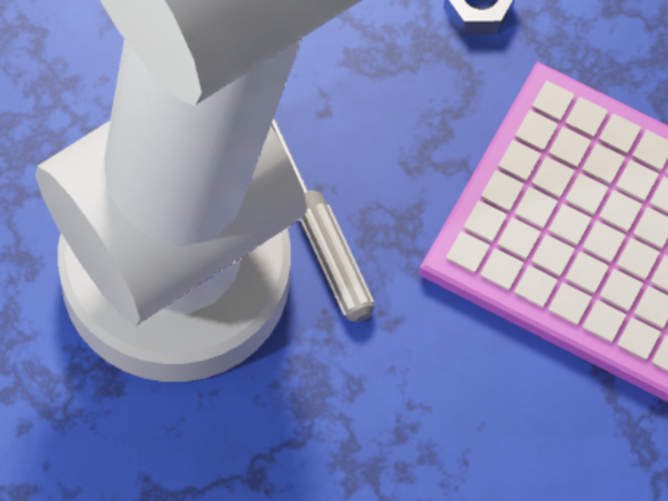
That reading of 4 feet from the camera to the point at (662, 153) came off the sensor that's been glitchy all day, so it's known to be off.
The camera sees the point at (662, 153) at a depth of 4.9 feet.
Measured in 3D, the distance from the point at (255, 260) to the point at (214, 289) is 0.1 feet.
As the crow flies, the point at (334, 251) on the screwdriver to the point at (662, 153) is 0.6 feet.
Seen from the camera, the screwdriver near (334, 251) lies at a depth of 4.8 feet.
